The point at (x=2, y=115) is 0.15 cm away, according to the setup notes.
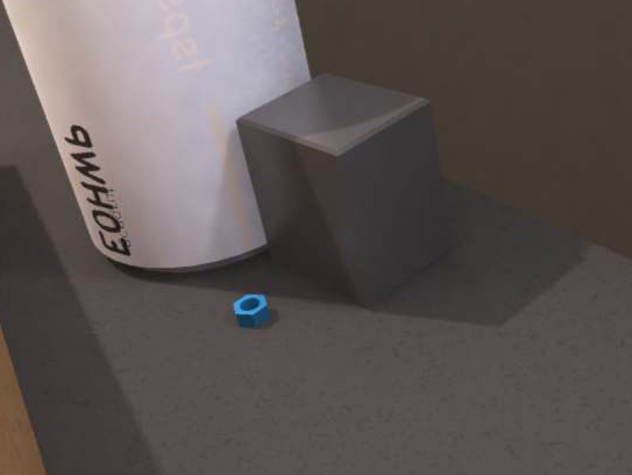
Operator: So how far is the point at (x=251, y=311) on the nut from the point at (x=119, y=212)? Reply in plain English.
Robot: Around 5.7 cm, point to point.
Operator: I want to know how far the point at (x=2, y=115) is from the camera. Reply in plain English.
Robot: I think there's been a mix-up: it looks like 46.7 cm, not 0.15 cm.
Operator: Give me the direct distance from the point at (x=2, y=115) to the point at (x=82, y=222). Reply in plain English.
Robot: Around 14.4 cm, point to point.
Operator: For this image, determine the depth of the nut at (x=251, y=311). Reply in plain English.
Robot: It's about 27.5 cm away.
